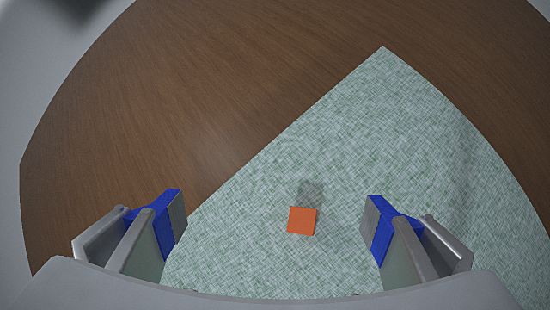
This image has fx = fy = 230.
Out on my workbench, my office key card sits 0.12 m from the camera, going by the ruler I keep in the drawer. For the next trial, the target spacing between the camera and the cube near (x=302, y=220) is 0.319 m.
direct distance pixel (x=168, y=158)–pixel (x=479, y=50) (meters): 2.876
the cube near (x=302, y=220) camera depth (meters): 0.391
